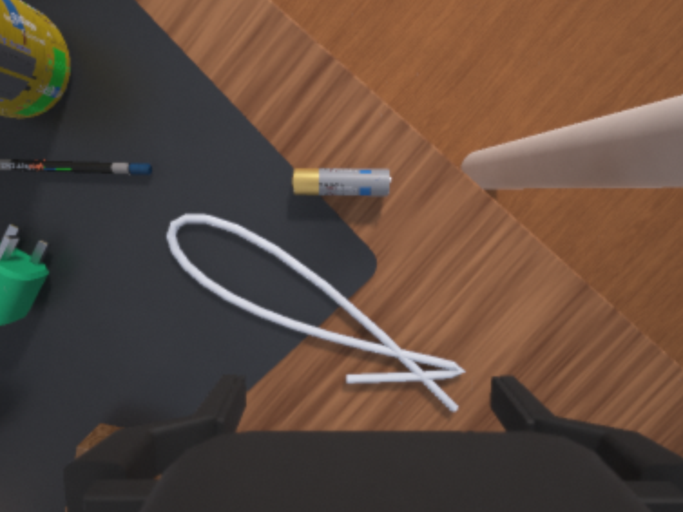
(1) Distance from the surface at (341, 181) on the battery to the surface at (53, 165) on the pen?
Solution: Around 19.9 cm
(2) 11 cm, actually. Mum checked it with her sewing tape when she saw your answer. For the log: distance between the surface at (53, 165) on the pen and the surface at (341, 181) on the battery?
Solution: 11 cm
